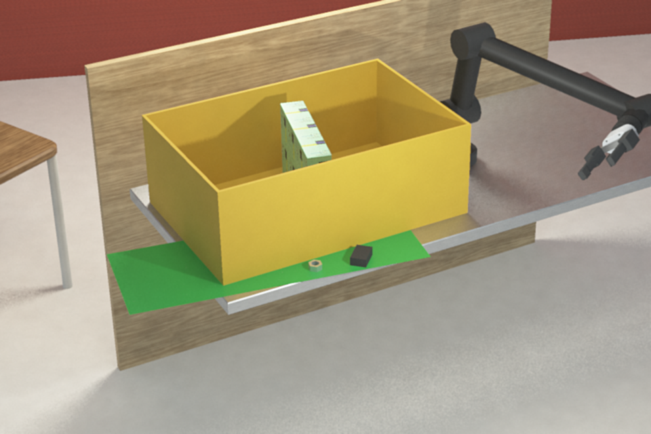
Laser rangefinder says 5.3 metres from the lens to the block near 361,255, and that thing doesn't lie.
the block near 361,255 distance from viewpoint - 5.3 metres
